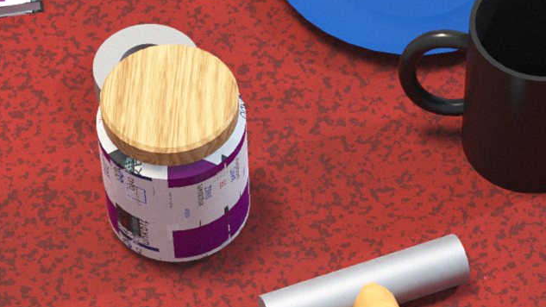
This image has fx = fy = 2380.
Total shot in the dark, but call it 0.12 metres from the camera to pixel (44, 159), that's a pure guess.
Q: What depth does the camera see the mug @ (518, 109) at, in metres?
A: About 1.25 metres.
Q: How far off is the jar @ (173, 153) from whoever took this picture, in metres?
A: About 1.21 metres.
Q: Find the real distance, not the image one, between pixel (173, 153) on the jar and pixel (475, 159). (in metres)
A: About 0.19 metres.
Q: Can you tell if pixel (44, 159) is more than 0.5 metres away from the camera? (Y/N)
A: Y.
